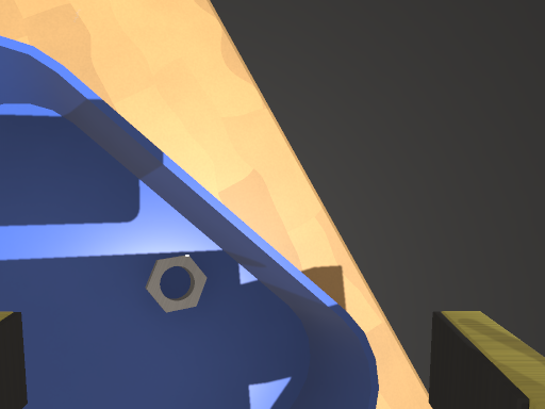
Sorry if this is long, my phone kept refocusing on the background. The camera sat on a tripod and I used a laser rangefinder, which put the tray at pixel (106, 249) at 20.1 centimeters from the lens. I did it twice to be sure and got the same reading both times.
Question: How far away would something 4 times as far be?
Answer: 80.4 centimeters

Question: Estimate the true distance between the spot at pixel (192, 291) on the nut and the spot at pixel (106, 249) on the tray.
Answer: About 4.1 centimeters

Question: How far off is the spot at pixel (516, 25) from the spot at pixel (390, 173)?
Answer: About 68.6 centimeters

